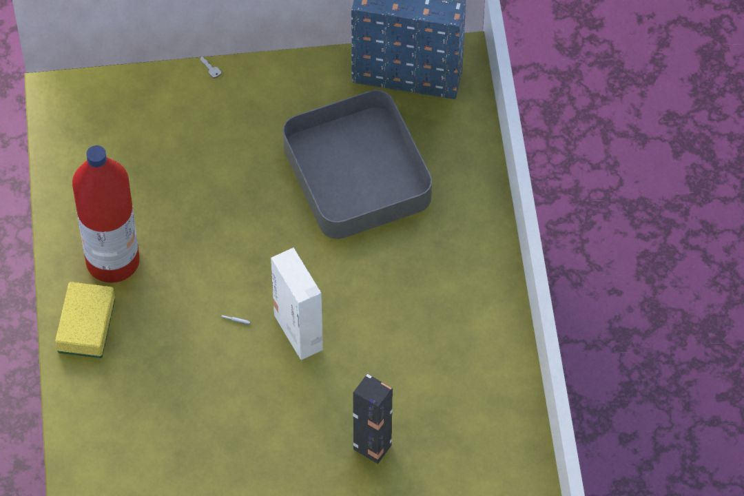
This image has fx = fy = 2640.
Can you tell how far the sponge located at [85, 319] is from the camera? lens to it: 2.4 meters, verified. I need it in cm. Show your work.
Depth: about 240.0 cm (your figure)
Answer: 240.0 cm
